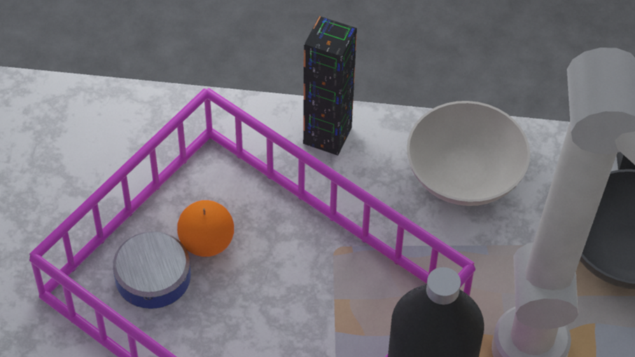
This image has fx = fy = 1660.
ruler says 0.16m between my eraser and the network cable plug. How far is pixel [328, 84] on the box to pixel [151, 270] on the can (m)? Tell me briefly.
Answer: About 0.28m, straight-line.
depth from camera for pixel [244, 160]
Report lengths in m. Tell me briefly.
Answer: About 1.94m.
